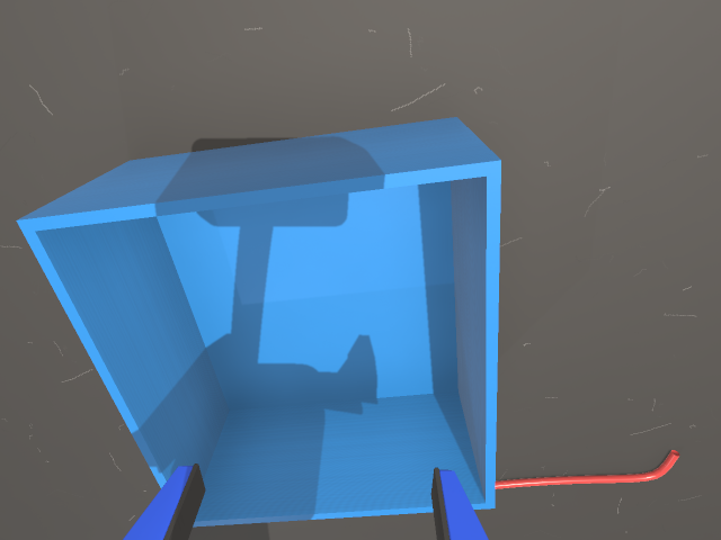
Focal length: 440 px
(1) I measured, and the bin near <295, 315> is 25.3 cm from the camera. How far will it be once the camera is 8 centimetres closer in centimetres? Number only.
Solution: 17.3
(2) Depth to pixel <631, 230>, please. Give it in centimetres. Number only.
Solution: 22.7
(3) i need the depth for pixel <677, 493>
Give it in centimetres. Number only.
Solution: 32.6
